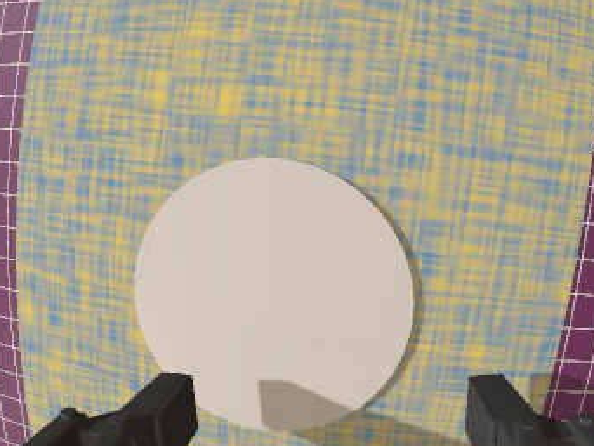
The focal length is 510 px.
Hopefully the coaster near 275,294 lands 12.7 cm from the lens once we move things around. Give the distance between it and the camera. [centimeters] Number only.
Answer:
17.4
